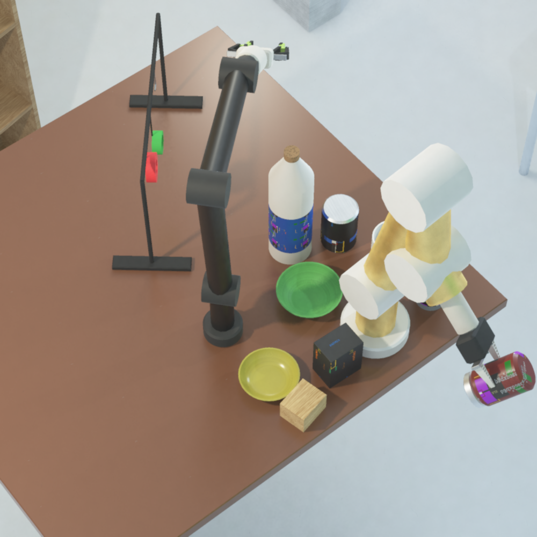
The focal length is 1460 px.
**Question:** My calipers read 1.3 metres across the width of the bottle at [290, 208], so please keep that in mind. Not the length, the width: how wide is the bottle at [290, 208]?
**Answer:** It looks closer to 0.09 metres, so I'd double-check that 1.3 metres.

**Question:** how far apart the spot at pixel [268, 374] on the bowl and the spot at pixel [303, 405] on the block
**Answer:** around 0.12 metres

